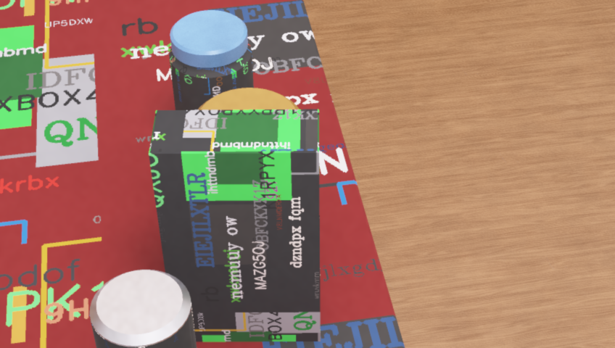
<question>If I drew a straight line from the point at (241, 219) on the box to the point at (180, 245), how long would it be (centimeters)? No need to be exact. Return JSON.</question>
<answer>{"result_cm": 4}</answer>
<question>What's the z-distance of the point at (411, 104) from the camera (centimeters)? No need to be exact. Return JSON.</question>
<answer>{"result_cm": 233}</answer>
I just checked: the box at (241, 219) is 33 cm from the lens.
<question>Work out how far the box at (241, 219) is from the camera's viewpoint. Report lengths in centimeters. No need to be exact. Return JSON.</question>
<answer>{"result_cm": 33}</answer>
